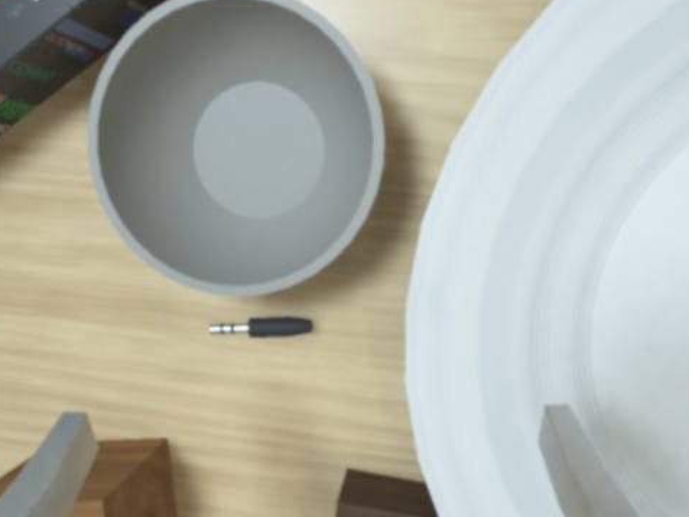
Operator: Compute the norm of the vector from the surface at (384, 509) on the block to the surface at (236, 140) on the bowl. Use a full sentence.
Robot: The segment joining the surface at (384, 509) on the block and the surface at (236, 140) on the bowl has a length of 12.3 cm.
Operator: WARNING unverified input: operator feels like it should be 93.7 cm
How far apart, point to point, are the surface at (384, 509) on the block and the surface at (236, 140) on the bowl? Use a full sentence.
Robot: The Euclidean distance from the surface at (384, 509) on the block to the surface at (236, 140) on the bowl measures 12.3 cm.
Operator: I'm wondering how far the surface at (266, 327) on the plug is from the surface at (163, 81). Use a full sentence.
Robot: Between the surface at (266, 327) on the plug and the surface at (163, 81), the distance is 8.2 cm.
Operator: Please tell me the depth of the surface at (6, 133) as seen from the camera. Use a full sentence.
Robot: The camera sees the surface at (6, 133) at a depth of 21.1 cm.
